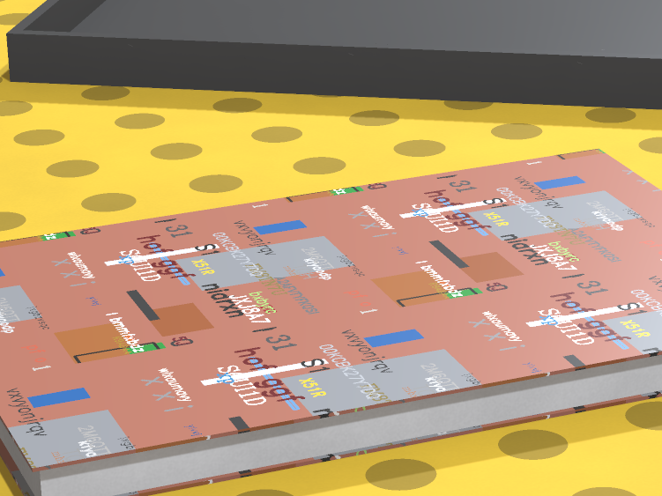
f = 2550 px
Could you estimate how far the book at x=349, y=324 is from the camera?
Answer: 66.2 cm
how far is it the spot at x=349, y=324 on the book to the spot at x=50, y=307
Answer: 8.1 cm
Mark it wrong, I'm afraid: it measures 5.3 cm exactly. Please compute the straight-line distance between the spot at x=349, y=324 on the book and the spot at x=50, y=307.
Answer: 5.3 cm
